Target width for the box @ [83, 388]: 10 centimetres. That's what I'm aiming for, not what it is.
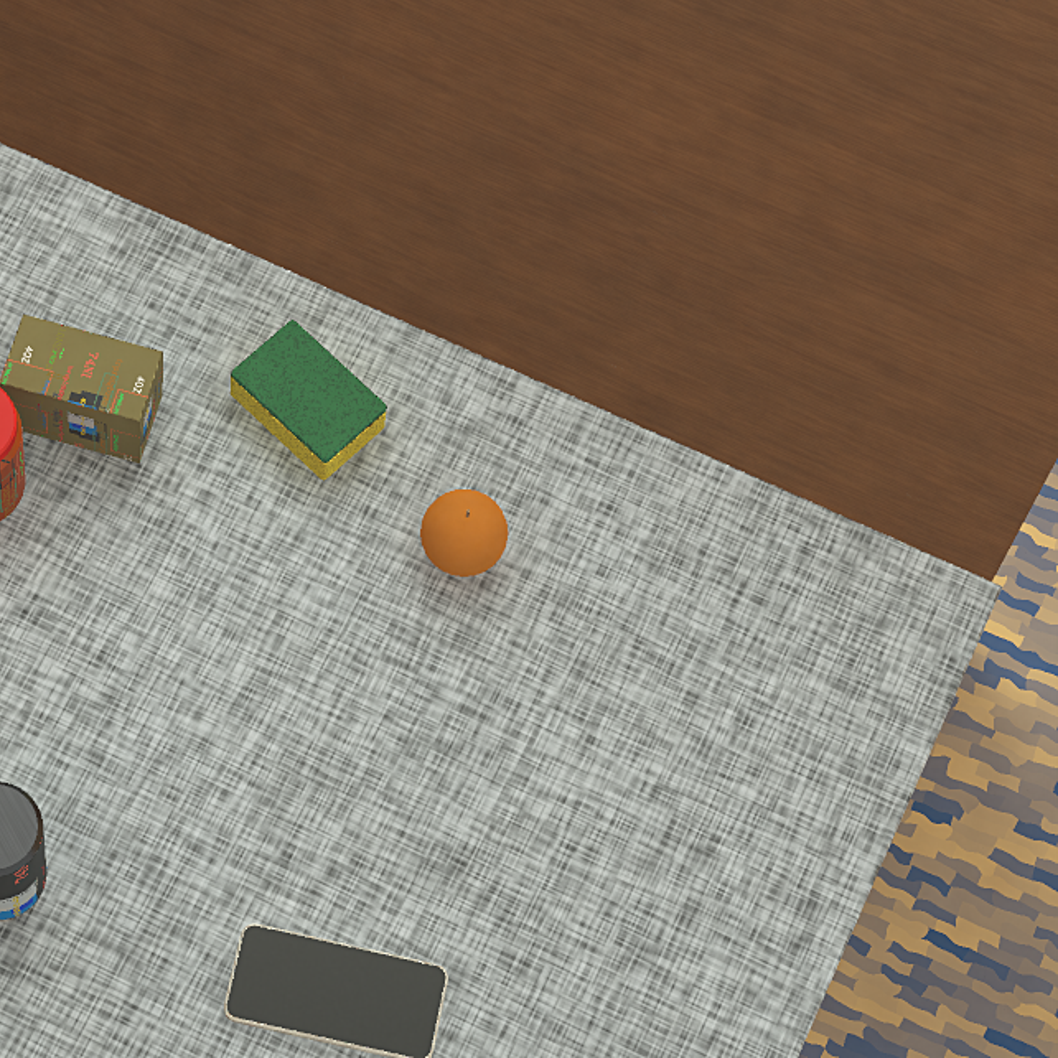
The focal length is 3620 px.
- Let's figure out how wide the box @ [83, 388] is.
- 12 centimetres.
